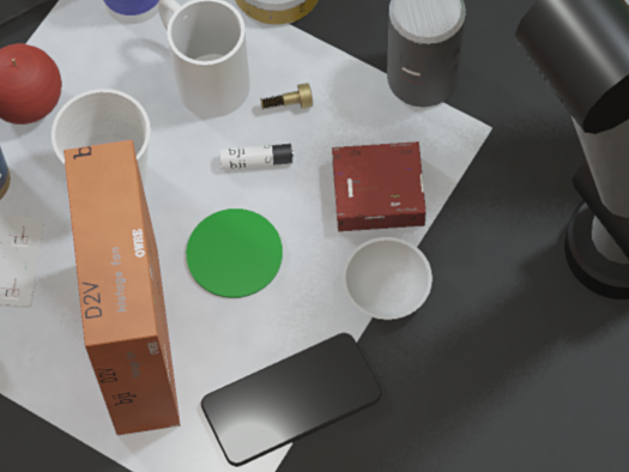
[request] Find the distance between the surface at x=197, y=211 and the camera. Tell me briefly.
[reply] In camera coordinates, the surface at x=197, y=211 has a depth of 1.67 metres.
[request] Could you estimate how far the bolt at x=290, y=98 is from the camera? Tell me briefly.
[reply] The bolt at x=290, y=98 has a depth from the camera of 1.7 metres.
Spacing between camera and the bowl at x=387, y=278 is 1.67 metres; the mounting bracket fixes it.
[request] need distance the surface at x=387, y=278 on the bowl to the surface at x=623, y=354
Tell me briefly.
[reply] Straight-line distance, the surface at x=387, y=278 on the bowl to the surface at x=623, y=354: 0.22 metres.
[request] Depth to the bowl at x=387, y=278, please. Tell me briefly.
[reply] In camera coordinates, the bowl at x=387, y=278 has a depth of 1.67 metres.
